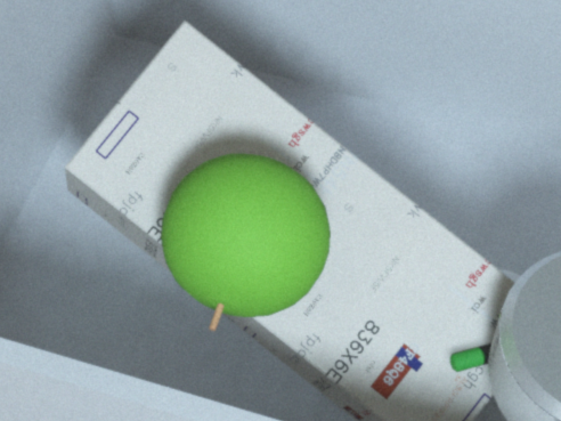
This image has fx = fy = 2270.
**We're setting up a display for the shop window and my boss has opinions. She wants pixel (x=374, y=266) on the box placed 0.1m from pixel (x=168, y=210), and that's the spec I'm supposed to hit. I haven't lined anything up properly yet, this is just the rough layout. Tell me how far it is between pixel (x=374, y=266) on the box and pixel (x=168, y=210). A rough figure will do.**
roughly 0.09m

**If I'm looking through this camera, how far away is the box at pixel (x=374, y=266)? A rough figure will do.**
roughly 0.89m

